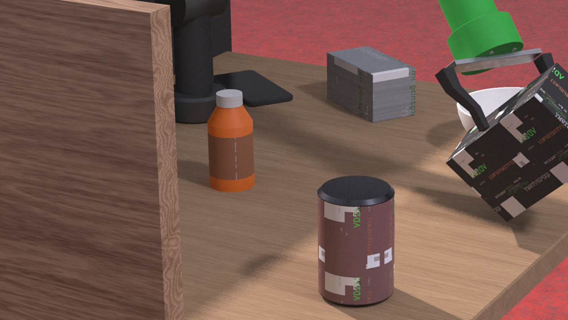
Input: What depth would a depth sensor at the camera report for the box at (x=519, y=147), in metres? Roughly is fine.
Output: approximately 1.6 m
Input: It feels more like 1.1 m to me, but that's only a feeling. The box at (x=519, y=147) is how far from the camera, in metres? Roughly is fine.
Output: approximately 1.6 m
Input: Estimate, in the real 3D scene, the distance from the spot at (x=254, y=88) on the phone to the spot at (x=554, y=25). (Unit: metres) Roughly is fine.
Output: approximately 3.5 m
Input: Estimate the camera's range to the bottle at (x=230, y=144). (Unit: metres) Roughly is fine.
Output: approximately 1.7 m
